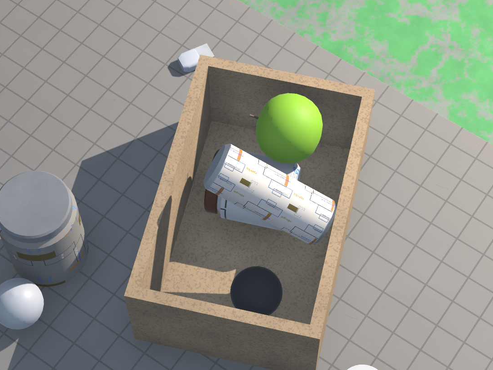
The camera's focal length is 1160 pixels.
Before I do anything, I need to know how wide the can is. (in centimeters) About 5.2 centimetres across.
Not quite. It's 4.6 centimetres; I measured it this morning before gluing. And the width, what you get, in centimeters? The answer is 4.6 centimetres.
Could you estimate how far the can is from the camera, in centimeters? 104.8 centimetres.
